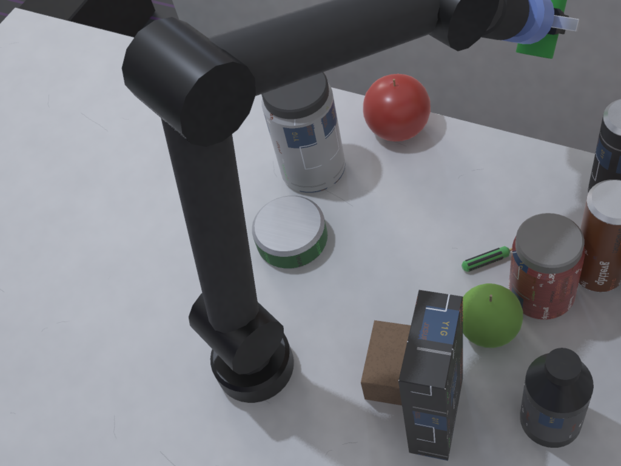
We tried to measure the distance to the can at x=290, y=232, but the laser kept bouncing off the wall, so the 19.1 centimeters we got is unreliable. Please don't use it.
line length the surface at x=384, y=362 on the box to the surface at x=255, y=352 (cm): 13.1
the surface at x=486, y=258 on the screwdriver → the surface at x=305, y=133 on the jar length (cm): 24.1
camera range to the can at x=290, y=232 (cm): 93.9
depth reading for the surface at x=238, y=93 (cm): 56.7
